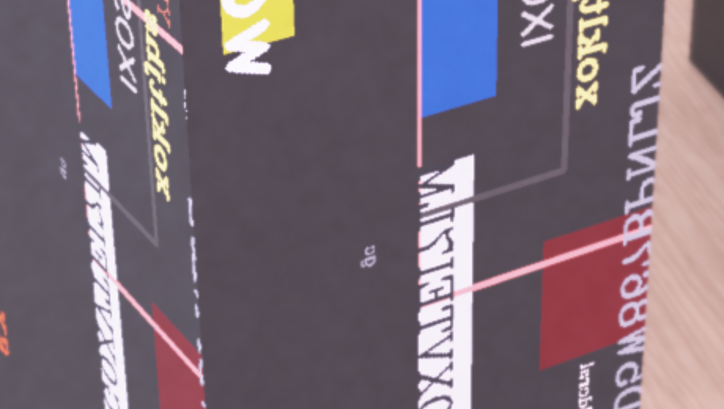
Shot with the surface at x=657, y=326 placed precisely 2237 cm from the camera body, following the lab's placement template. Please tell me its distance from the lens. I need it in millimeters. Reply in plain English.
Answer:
Roughly 2237 millimetres. The 2237 cm figure must have the wrong number or unit.
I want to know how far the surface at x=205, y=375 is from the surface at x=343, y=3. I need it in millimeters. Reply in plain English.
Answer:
~38 millimetres
